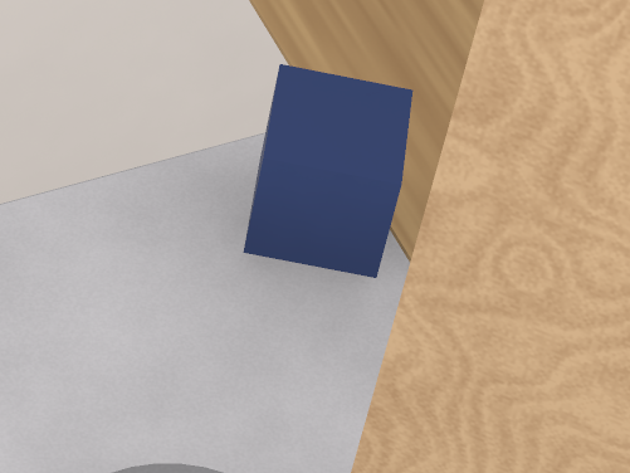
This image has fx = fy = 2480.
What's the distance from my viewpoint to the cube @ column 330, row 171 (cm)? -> about 52.6 centimetres
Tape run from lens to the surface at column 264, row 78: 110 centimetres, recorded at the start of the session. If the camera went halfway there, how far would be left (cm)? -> 55 centimetres
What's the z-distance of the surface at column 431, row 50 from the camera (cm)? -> about 60.4 centimetres
